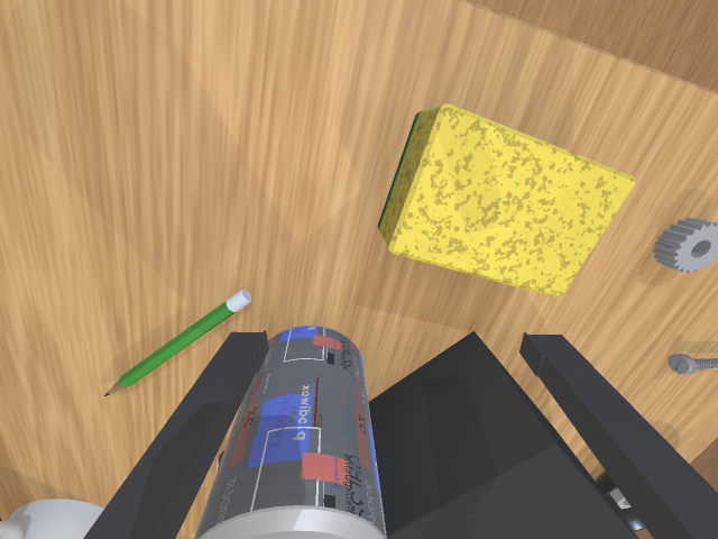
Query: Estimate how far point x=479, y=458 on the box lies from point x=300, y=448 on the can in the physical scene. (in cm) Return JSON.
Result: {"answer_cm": 9.2}
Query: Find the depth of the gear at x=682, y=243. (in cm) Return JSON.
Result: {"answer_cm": 17.4}
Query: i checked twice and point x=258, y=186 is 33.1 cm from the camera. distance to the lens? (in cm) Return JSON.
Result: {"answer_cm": 33.1}
